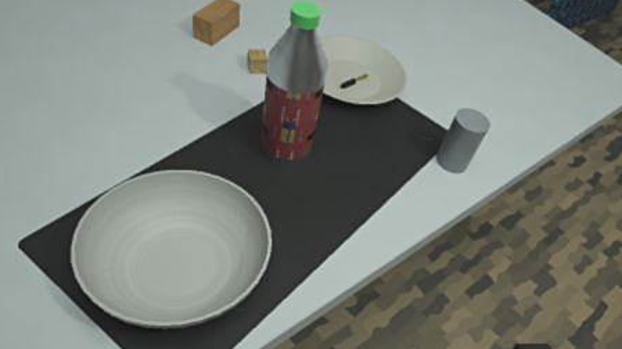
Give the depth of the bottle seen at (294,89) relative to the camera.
~538 millimetres.

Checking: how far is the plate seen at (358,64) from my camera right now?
~796 millimetres.

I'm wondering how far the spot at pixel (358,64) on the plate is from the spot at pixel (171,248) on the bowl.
~431 millimetres.

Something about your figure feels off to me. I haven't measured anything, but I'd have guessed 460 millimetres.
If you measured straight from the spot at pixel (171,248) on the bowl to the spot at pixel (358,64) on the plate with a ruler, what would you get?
~431 millimetres.

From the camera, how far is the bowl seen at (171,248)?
~522 millimetres.

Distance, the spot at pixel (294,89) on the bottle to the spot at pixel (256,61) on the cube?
~212 millimetres.

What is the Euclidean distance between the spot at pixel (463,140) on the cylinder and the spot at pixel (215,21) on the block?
~396 millimetres.

